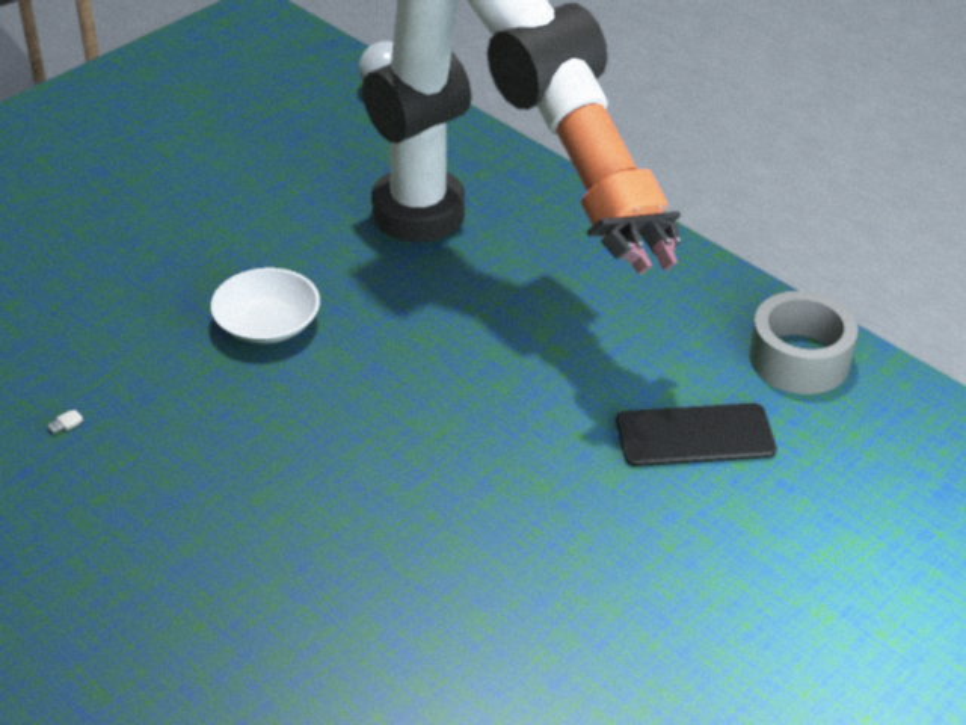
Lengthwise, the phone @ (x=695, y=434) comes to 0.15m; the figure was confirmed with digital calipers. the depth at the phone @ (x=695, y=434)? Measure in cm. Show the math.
True size ~ 15.0 cm (given)
Edges: (620, 439), (771, 429)
Size in the image = sqrt((771 - 620)**2 + (439 - 429)**2) = 151 px
Focal length ~ 1680 px
Distance = focal length * true size / size in the image = 1680 * 15.0 / 151 = 166.9 cm
